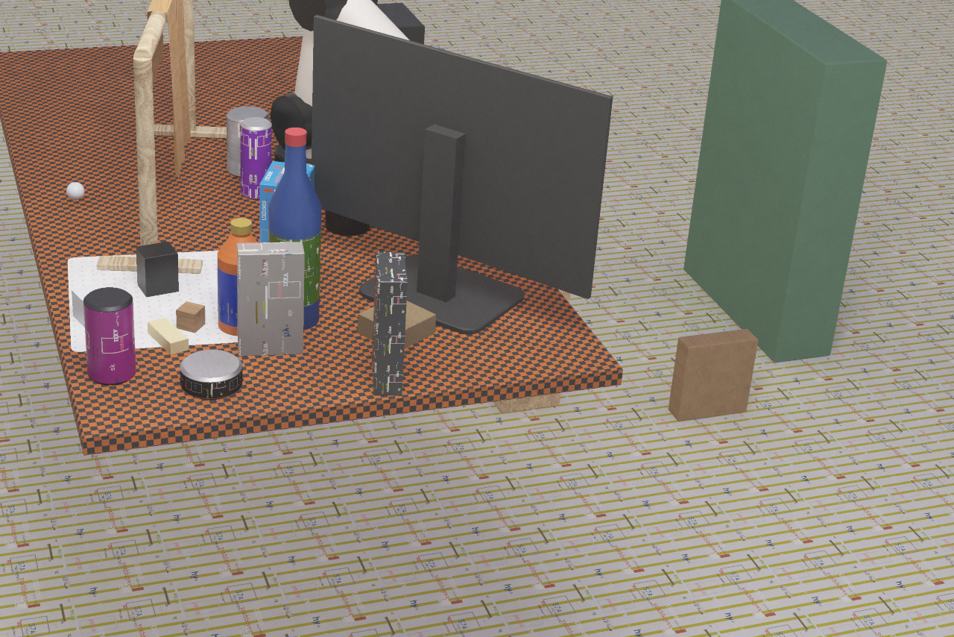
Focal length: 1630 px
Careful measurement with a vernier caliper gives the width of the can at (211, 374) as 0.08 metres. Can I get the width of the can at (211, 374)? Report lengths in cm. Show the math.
Real size = 8.0 cm (given)
So the width is 8.0 cm.
